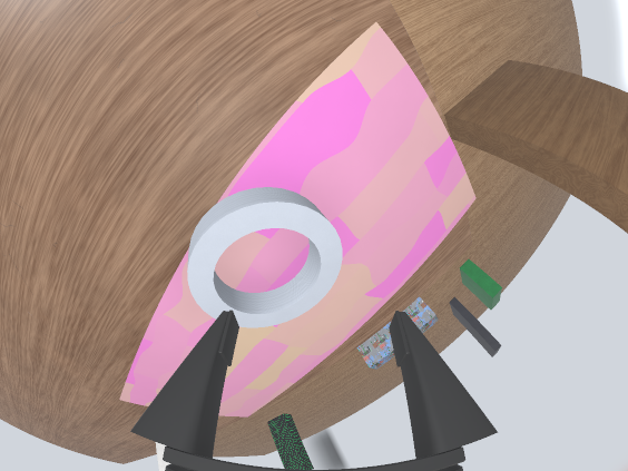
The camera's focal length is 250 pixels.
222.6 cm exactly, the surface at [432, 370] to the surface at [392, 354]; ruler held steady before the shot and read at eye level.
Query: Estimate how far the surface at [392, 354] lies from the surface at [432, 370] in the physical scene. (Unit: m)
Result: 2.226 m
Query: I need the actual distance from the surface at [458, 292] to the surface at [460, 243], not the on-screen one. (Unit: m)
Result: about 3.128 m
